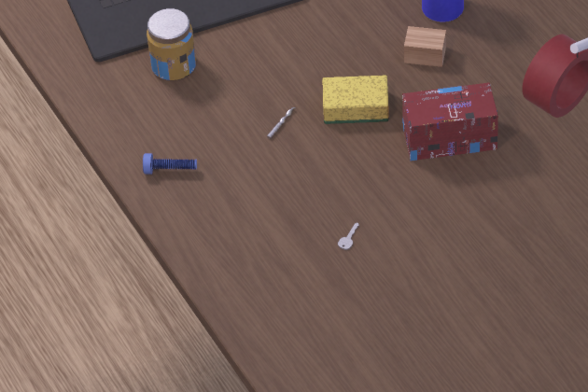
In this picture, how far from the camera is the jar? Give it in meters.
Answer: About 3.41 m.
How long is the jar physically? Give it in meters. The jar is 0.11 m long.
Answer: 0.11 m.
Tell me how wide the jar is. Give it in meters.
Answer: About 0.07 m.
